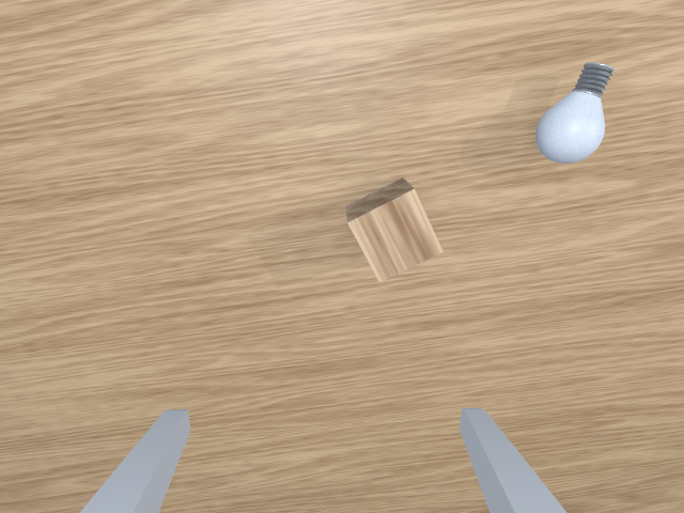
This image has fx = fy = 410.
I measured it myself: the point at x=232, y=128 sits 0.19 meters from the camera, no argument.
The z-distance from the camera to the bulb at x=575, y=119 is 0.167 meters.
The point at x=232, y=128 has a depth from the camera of 0.19 meters.
